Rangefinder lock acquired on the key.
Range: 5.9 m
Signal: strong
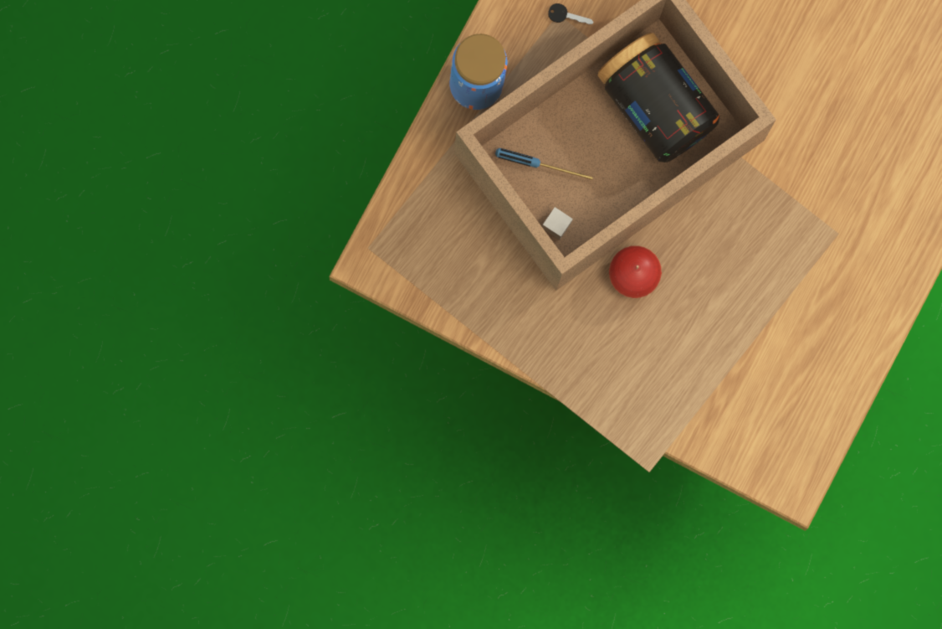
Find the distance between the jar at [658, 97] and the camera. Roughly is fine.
5.8 m

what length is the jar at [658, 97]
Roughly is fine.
0.2 m

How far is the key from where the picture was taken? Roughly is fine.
5.9 m

